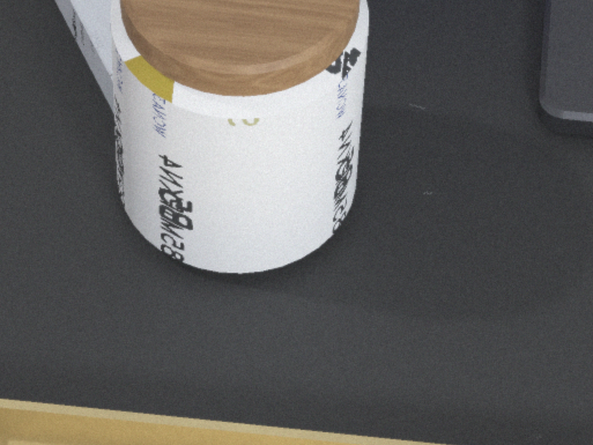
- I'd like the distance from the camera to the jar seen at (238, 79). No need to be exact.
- Approximately 81 cm
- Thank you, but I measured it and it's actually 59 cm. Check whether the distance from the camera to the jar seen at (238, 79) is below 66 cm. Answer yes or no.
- Yes
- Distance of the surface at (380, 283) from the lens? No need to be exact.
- Approximately 65 cm
